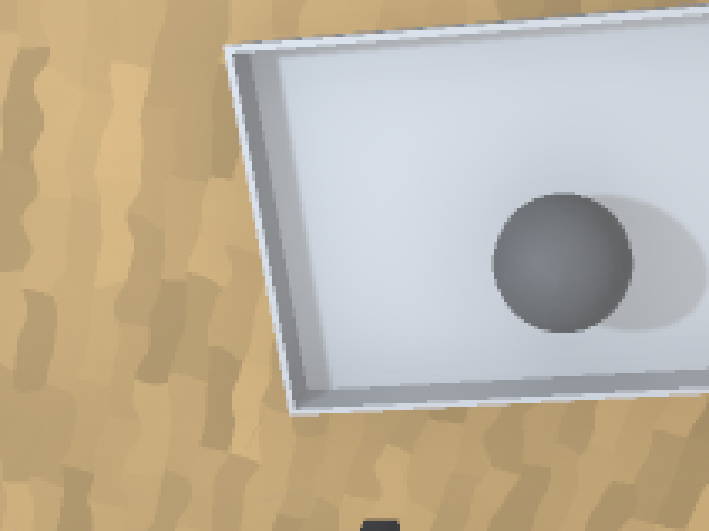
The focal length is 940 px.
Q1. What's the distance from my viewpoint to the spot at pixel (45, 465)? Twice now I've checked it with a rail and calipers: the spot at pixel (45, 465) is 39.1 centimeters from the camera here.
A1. 39.1 centimeters.

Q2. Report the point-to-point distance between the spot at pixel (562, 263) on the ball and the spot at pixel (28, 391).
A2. ~21.7 centimeters.

